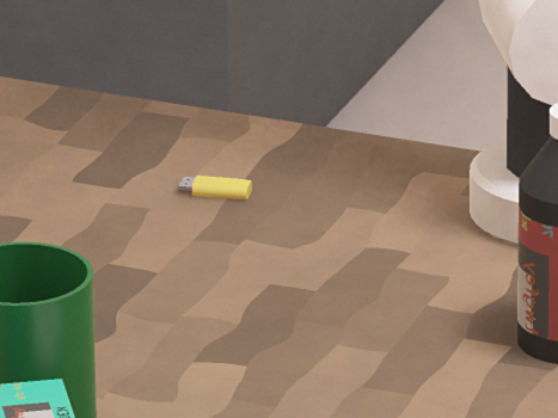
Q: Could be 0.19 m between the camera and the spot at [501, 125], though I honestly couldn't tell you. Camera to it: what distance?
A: 5.34 m.
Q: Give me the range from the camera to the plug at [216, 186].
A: 3.57 m.
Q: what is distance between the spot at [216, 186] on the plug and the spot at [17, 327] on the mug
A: 0.38 m.
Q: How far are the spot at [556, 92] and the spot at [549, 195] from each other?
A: 0.15 m.
